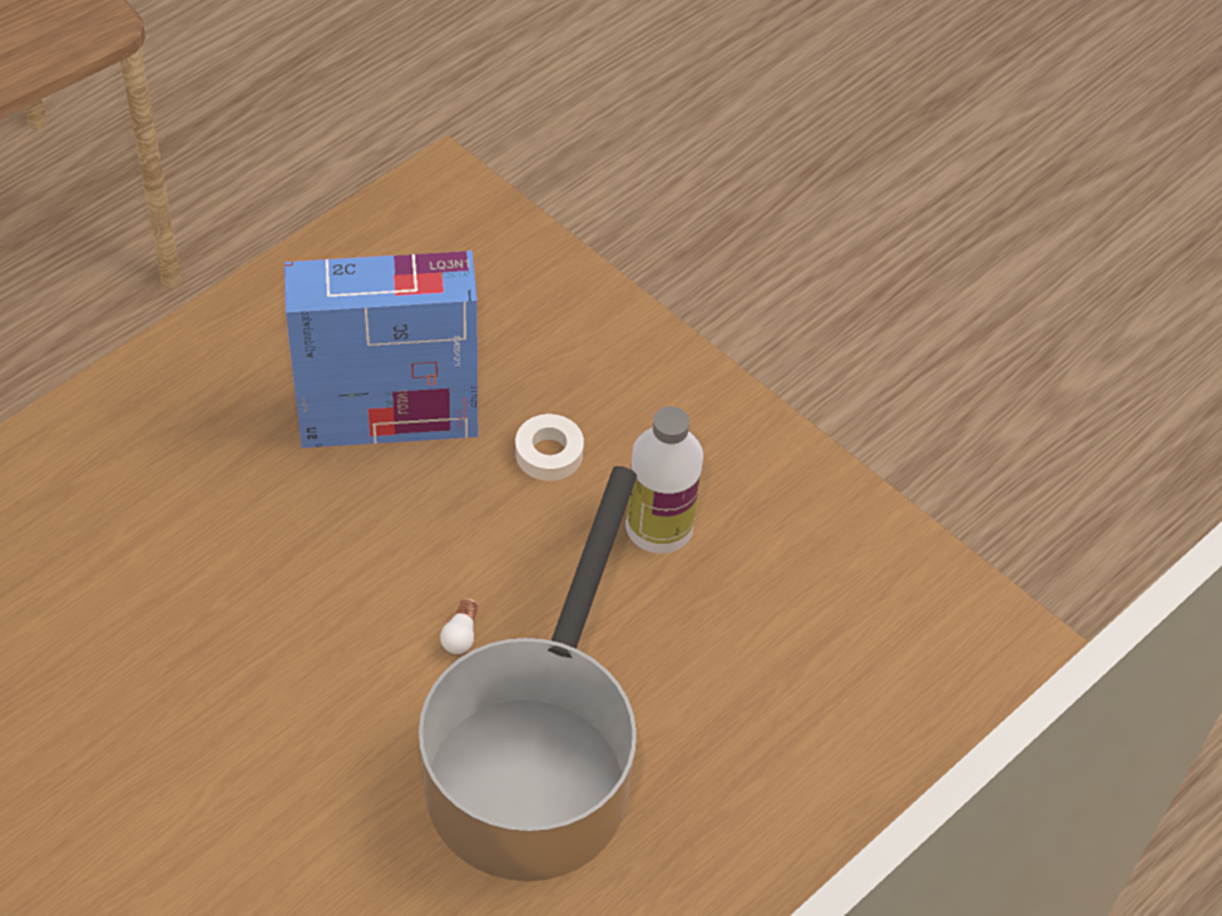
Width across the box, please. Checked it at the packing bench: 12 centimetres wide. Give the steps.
Actual size: about 12.0 cm (given)
So the width is 12.0 cm.
